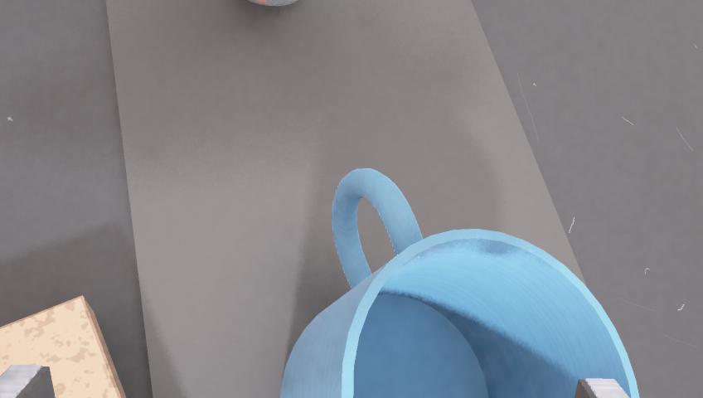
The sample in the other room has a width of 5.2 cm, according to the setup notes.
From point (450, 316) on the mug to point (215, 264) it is 10.2 cm.
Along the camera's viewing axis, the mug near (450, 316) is 22.1 cm out.
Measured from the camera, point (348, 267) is 20 cm away.
